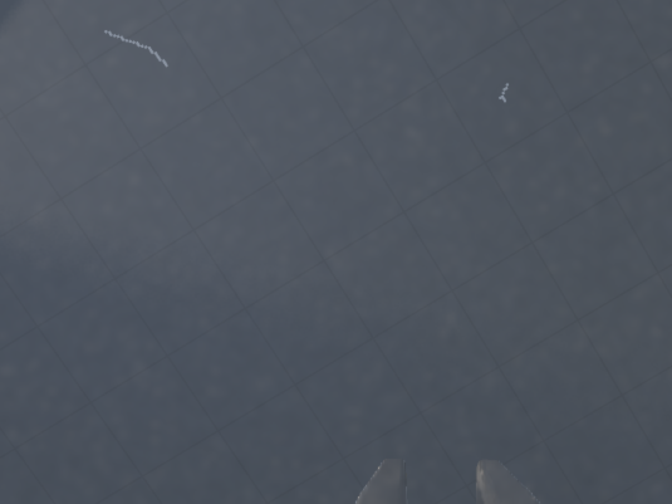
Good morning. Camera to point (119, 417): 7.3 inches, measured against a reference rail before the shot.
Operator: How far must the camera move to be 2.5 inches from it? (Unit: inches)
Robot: 4.8 inches
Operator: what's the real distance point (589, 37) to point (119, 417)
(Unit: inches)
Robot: 5.6 inches
